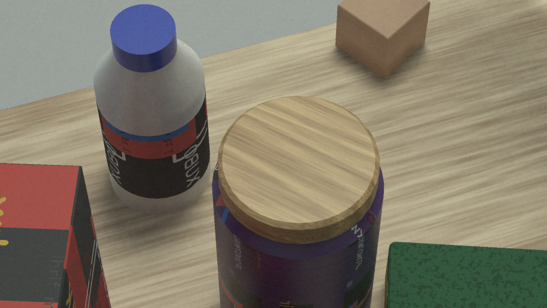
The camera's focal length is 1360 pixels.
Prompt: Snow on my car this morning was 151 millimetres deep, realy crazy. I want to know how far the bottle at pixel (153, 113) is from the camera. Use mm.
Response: 632 millimetres.

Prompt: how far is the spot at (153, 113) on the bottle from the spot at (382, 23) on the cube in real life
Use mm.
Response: 156 millimetres.

